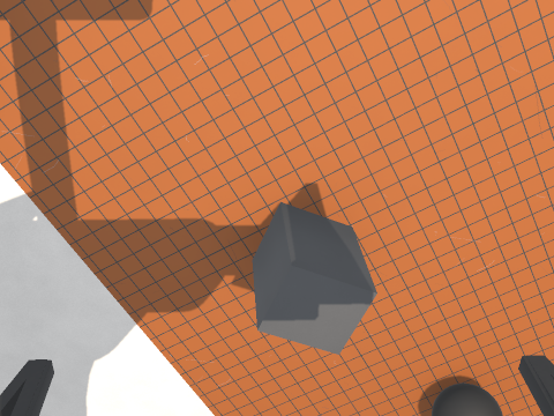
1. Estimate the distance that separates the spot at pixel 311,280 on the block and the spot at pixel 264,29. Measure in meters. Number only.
0.11
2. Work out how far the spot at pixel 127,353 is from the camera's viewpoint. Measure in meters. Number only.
0.336
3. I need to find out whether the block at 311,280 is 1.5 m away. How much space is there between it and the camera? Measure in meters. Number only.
0.251
